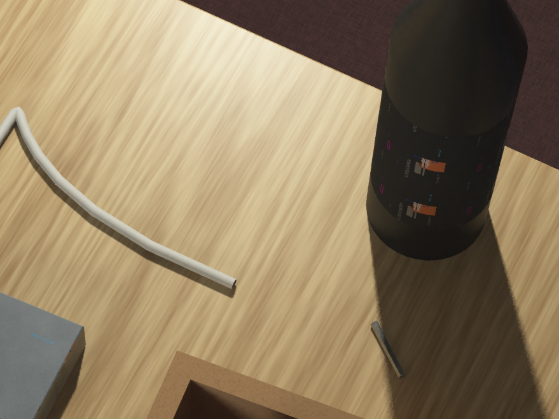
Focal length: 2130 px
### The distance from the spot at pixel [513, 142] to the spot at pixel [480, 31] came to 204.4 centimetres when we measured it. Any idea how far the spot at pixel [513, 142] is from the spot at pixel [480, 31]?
204.4 centimetres.

